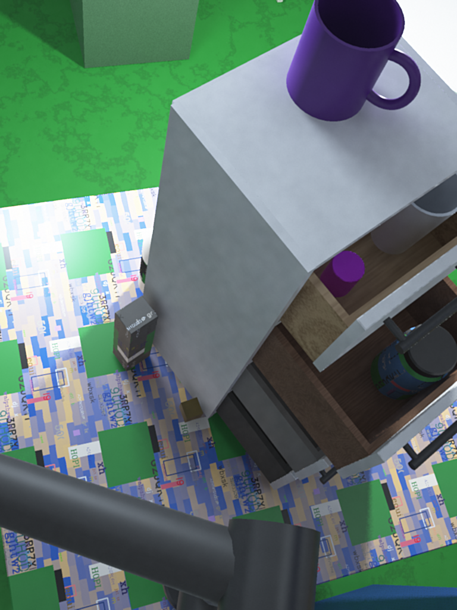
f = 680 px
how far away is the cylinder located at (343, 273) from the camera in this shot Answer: Around 68 centimetres.
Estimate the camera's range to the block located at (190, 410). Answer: Around 106.5 centimetres.
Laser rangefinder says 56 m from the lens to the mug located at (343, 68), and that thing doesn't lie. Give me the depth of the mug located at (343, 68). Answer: I think there's been a mix-up: it looks like 56 centimetres, not 56 m.
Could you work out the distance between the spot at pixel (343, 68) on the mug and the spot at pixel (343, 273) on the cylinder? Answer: Around 20.5 centimetres.
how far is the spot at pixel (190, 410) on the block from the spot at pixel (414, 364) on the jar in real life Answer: Around 43 centimetres.
